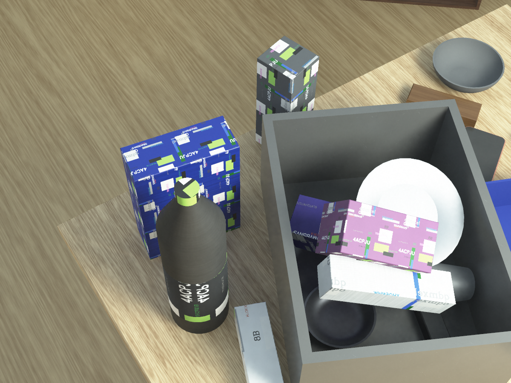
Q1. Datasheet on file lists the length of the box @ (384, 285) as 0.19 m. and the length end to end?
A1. 0.19 m end to end.

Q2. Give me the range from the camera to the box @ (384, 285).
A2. The camera is 0.96 m from the box @ (384, 285).

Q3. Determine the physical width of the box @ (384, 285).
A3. 0.054 m wide.

